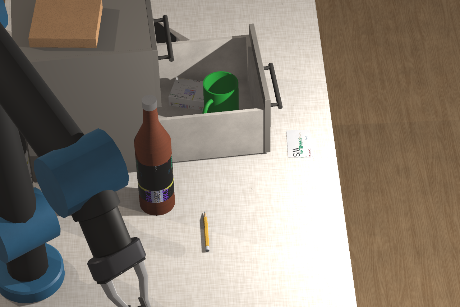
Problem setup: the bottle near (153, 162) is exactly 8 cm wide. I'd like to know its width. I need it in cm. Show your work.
Physical size = 8.0 cm (as stated)
No estimate is needed, so the answer is 8.0 cm.
